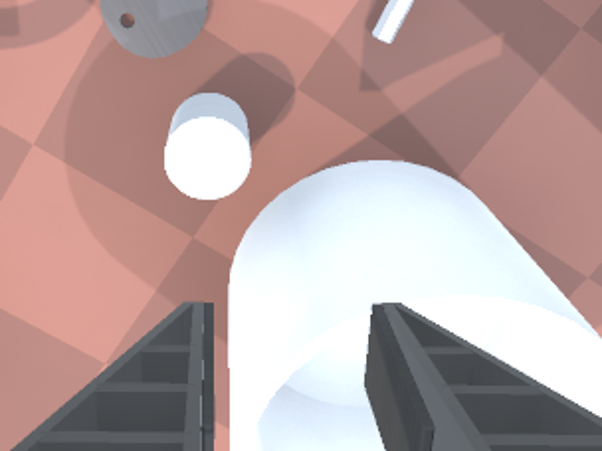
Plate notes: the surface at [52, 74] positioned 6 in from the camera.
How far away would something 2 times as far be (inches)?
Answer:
12
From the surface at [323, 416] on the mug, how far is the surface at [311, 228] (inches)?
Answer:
2.5
